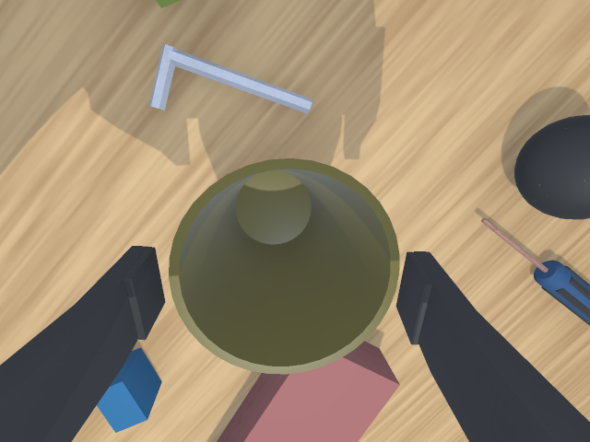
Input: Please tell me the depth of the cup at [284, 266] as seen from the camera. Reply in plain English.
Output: Approximately 0.18 m.
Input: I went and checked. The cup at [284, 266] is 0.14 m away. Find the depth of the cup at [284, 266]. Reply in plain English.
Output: That's 0.14 m.
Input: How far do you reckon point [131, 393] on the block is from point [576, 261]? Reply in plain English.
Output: It comes to 0.24 m.
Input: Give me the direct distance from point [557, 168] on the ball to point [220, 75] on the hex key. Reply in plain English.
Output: I get 0.14 m.
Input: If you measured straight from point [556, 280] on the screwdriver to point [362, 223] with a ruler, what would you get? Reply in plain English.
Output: Straight line: 0.14 m.
